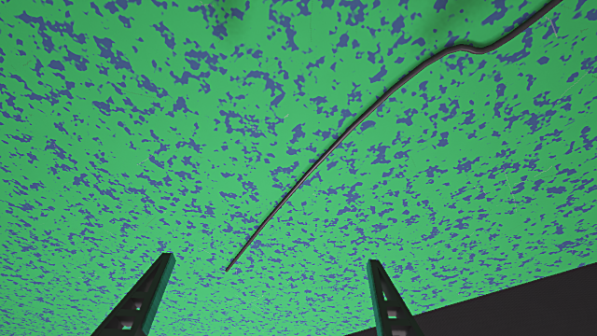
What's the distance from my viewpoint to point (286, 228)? 9 inches
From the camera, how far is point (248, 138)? 7 inches
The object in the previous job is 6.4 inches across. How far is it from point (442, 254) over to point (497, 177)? 4 inches
